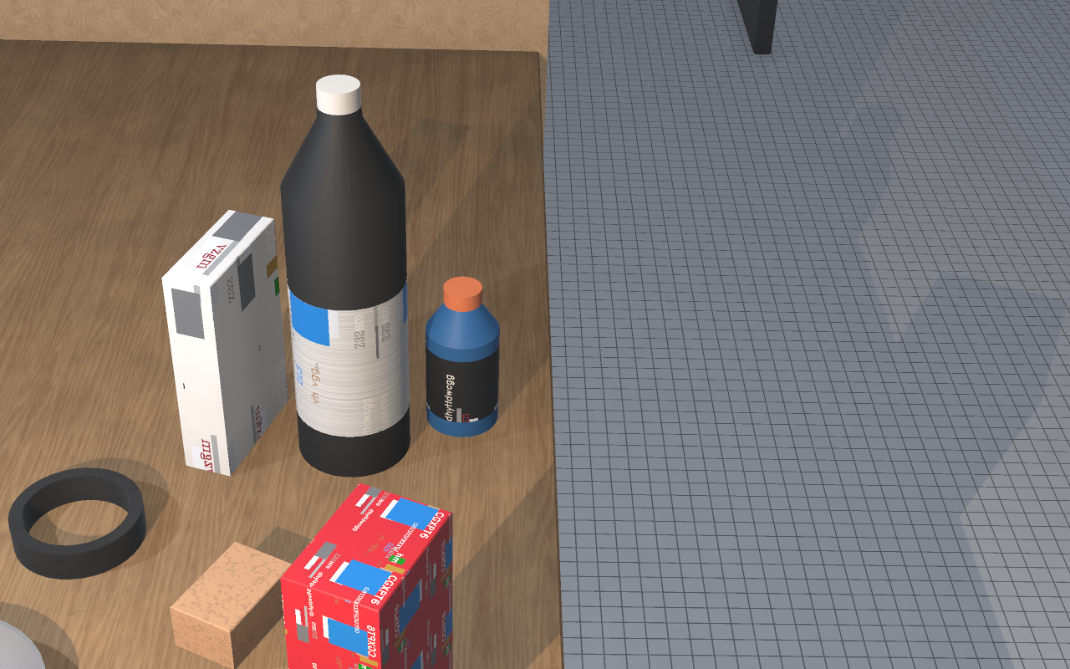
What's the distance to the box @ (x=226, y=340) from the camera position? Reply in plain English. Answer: It's about 111.4 cm away.
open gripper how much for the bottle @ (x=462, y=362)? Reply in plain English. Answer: About 5.7 cm.
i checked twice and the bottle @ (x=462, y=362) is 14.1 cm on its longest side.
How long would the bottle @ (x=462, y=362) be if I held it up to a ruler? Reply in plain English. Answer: I'll go with the given 14.1 cm.
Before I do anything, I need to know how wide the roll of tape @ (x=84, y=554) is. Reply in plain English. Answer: 9.8 cm
